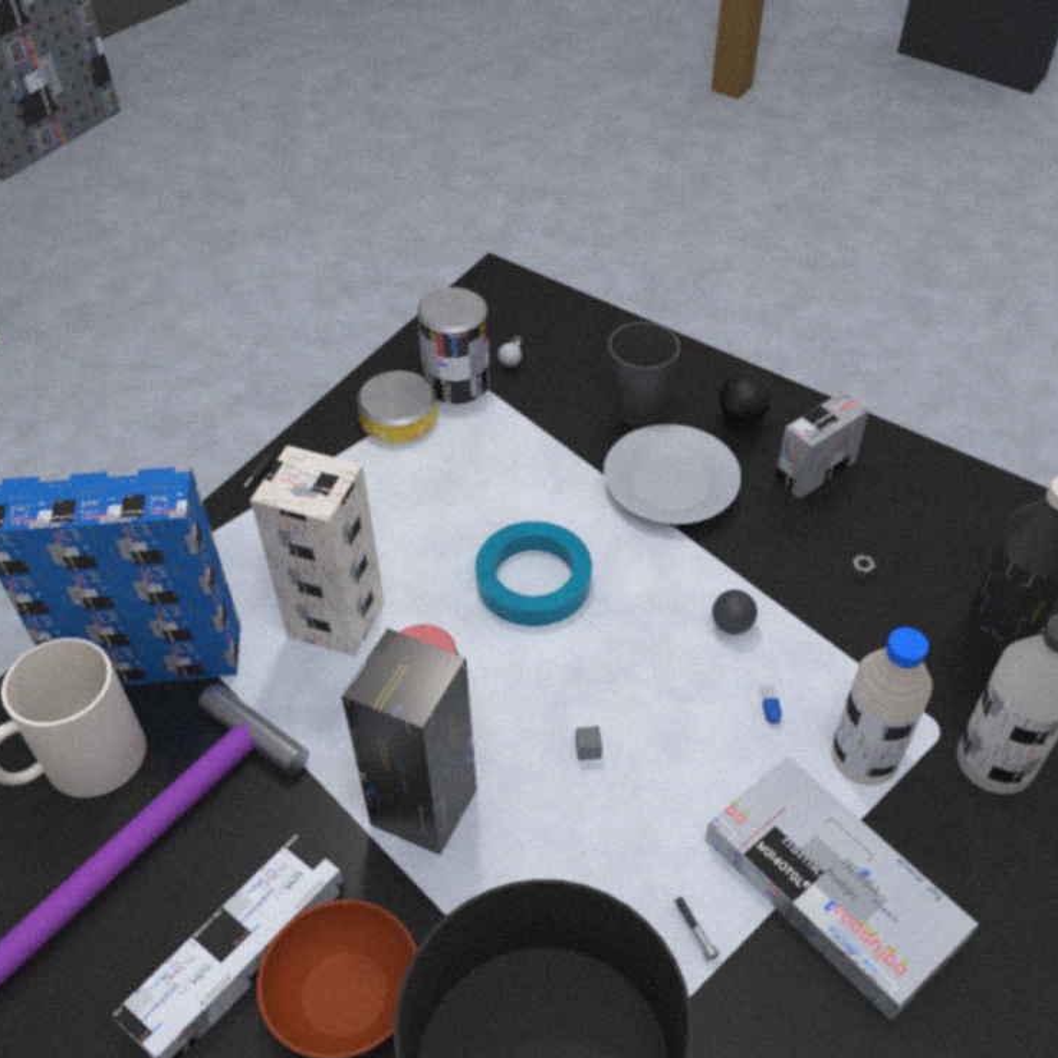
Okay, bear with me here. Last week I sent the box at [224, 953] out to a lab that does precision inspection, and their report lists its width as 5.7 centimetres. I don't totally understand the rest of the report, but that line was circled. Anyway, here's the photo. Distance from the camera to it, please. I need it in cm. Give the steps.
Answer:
True size = 5.7 cm, as given
Edge pixels: (206, 924), (257, 976)
Apparent size = sqrt((257 - 206)^2 + (976 - 924)^2) = 73 px
Focal length: about 1230 px
Distance = focal length * true size / apparent size = 1230 * 5.7 / 73 = 96.0 cm
